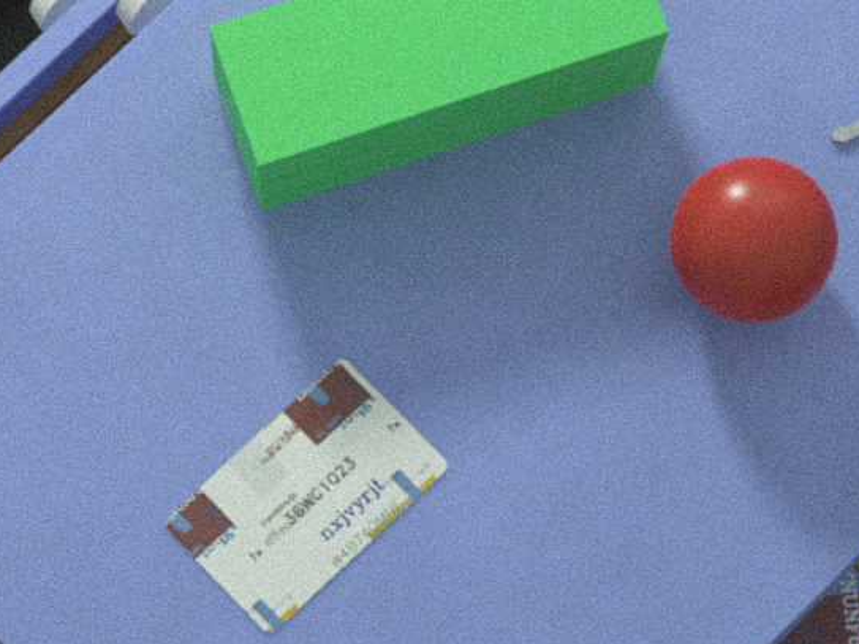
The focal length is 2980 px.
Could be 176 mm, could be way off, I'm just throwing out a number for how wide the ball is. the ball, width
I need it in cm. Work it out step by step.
Depth: about 99.9 cm
Endpoints: (694, 299), (813, 180)
Size in the image = sqrt((813 - 694)^2 + (299 - 180)^2) = 168 px
Actual size = depth * size in the image / focal length = 99.9 * 168 / 2980 = 5.6 cm
